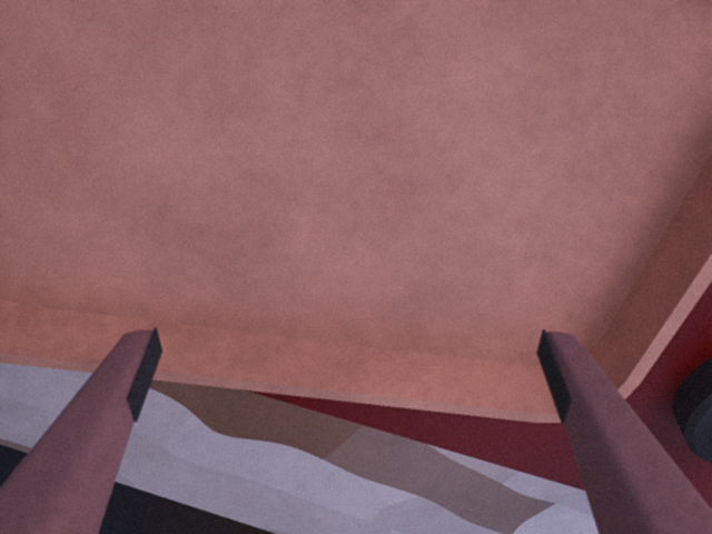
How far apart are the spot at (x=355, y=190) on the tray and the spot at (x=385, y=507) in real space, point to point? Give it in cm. 25.3 centimeters
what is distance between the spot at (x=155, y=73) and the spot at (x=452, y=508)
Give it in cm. 32.8 centimeters
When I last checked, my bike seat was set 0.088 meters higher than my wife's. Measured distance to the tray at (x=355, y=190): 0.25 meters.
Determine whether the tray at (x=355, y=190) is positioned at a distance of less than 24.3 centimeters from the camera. nope
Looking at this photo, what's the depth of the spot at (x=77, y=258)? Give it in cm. 27.7 centimeters
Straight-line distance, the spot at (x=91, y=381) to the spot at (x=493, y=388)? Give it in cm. 21.2 centimeters
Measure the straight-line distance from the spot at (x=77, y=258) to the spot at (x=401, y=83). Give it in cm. 16.9 centimeters
